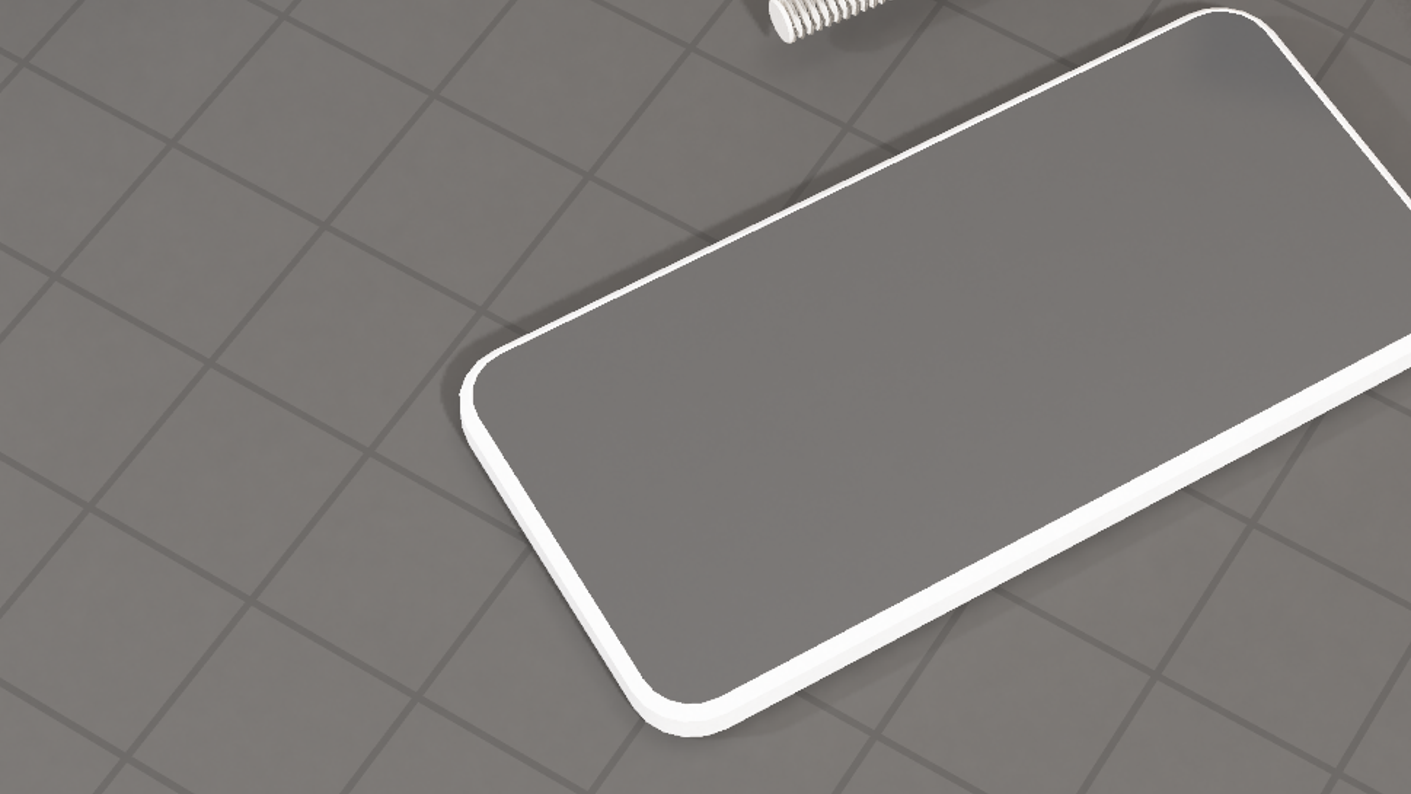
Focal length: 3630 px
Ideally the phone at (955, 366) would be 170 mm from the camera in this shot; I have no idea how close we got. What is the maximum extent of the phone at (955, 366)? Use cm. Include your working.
Distance ≈ 55.2 cm
Opposite edges: (549, 571), (1363, 141)
Size in pixels = √((1363 - 549)² + (571 - 141)²) = 921 px
True size = distance · size in pixels / focal length = 55.2 · 921 / 3630 = 14.0 cm
